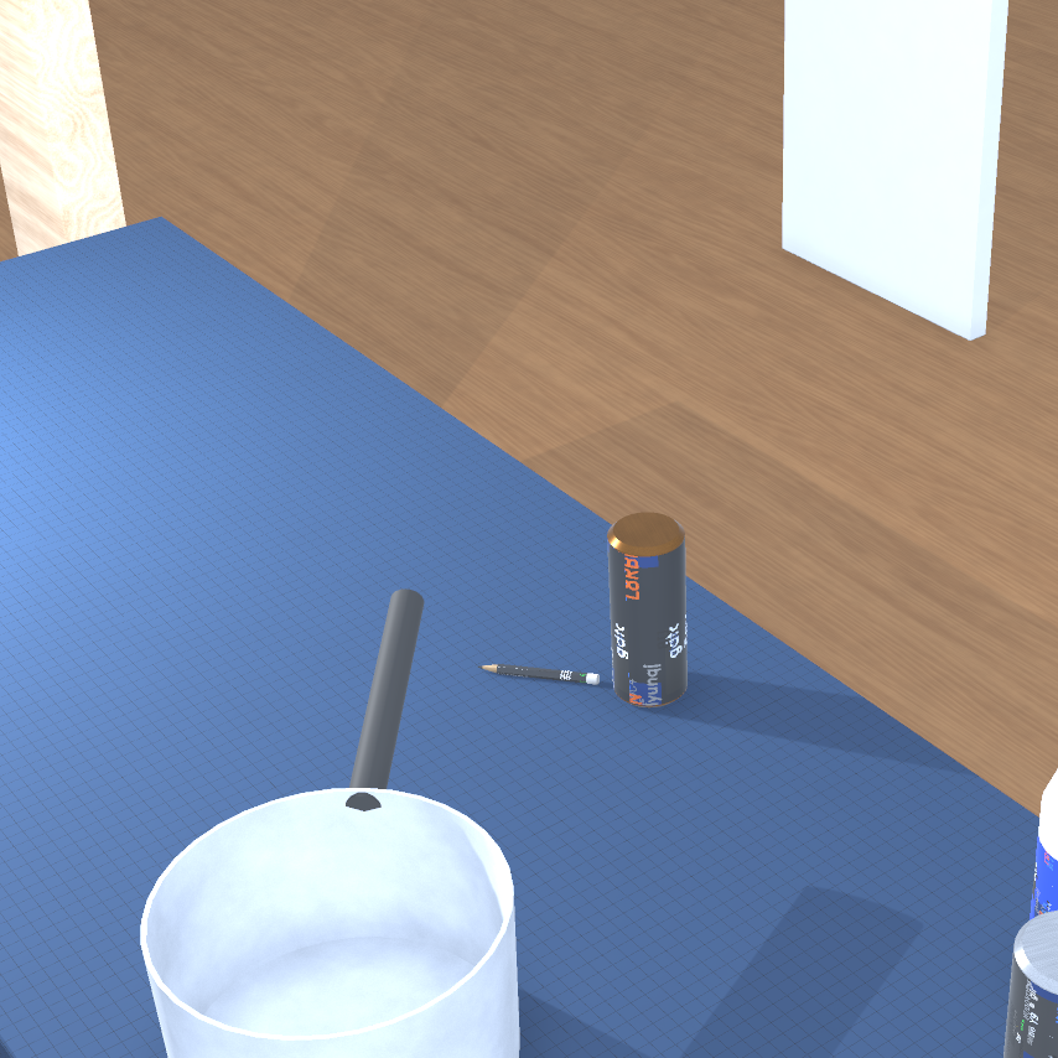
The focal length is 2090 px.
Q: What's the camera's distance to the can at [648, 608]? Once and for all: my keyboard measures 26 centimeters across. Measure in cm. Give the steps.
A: Real span ≈ 13.9 cm
Endpoints: (645, 513), (651, 706)
Apparent span = sqrt((651 - 645)^2 + (706 - 513)^2) = 193 px
Depth = focal length * real span / apparent span = 2090 * 13.9 / 193 = 150.5 cm
